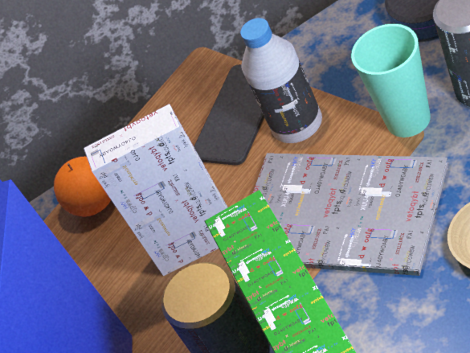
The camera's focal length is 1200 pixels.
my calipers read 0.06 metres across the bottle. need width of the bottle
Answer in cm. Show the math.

Real size = 6.0 cm (your figure)
So the width is 6.0 cm.
